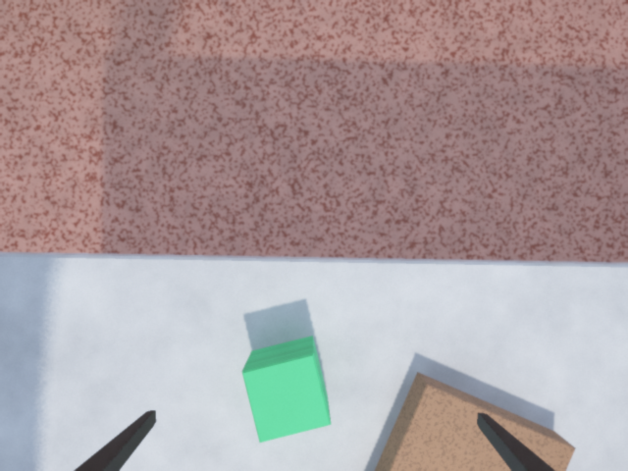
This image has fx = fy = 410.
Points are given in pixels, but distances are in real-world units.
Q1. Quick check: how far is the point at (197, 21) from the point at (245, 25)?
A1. 12.7 cm

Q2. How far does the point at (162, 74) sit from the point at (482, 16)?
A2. Roughly 86.4 cm.

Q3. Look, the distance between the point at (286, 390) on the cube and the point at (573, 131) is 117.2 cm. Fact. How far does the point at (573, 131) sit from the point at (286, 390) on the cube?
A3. It comes to 117.2 cm.

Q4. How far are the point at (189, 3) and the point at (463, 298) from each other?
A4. Straight line: 111.6 cm.

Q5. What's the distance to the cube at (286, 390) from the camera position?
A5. That's 25.6 cm.

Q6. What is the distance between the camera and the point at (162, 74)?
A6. The depth is 108.2 cm.

